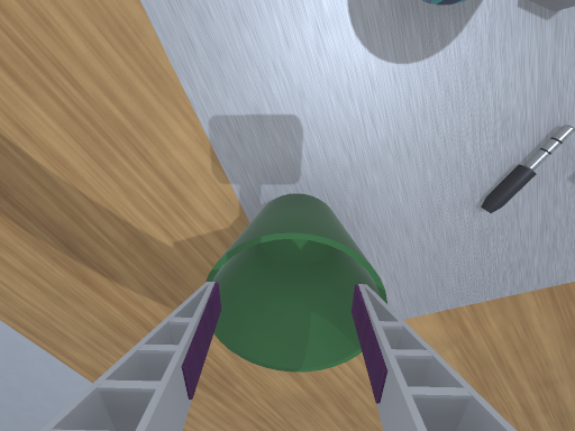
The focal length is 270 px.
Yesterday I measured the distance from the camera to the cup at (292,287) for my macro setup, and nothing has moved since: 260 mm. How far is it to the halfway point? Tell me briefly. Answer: That comes to 130 mm.
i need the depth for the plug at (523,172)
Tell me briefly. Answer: It's 221 mm away.
